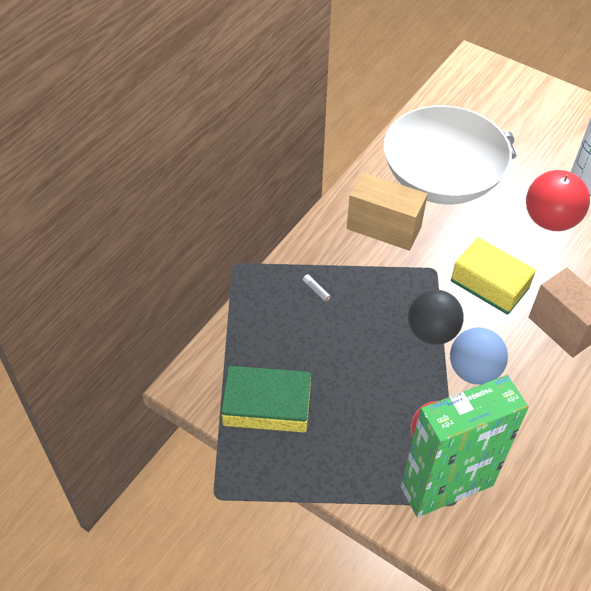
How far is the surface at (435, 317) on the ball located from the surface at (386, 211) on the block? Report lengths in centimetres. Approximately 17.3cm.
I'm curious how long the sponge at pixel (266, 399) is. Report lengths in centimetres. Approximately 9.6cm.
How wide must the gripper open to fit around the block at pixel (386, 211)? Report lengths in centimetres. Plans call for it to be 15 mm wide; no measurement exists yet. Approximately 10cm.
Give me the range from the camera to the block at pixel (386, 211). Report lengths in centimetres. Approximately 113.6cm.
